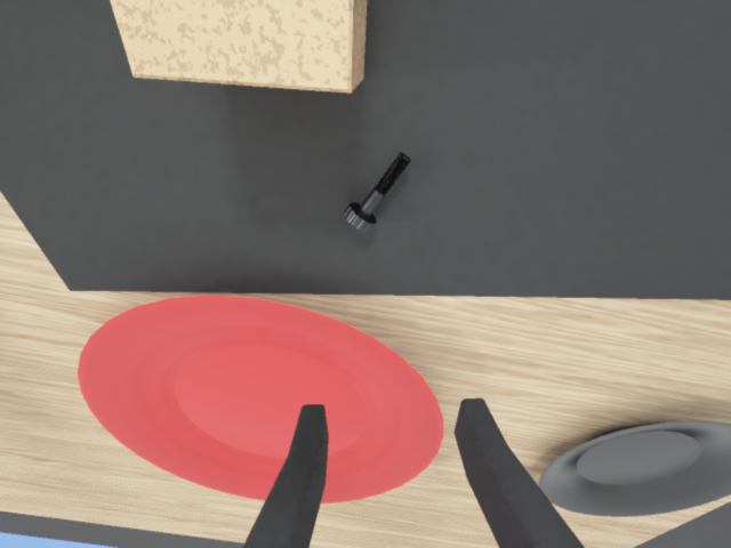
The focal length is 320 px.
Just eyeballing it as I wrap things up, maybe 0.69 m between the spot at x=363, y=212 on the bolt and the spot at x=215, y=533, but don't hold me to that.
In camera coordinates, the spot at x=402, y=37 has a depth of 0.11 m.
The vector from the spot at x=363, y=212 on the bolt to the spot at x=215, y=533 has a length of 0.5 m.
